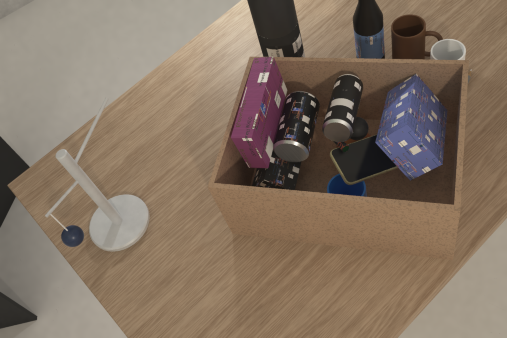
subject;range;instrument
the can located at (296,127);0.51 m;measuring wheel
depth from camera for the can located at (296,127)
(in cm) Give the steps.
Distance = 51.0 cm (from the question)
There's nothing to calculate: the depth is 51.0 cm.
